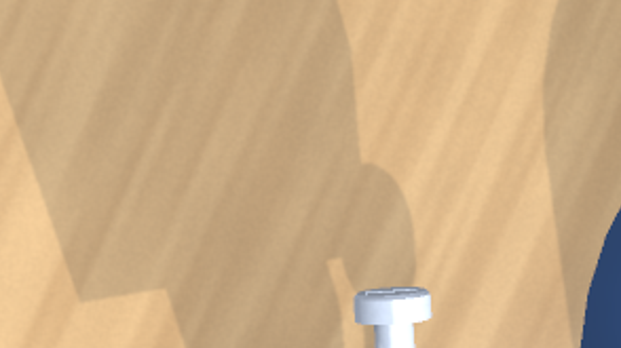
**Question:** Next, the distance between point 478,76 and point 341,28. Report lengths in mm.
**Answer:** 22 millimetres

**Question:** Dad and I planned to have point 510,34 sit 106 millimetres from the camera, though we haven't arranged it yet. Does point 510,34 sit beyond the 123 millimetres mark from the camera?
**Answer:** yes

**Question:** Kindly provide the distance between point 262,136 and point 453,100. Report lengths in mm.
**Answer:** 30 millimetres

